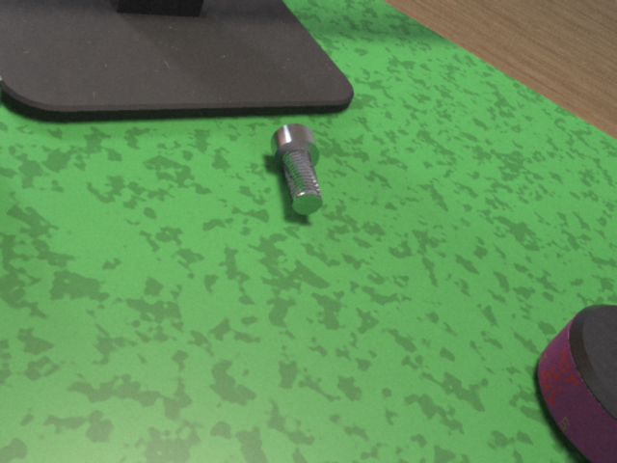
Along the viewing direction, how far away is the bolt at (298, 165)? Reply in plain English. Roughly 367 millimeters from the viewpoint.
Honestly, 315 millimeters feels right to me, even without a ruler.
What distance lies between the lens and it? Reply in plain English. Close to 367 millimeters.
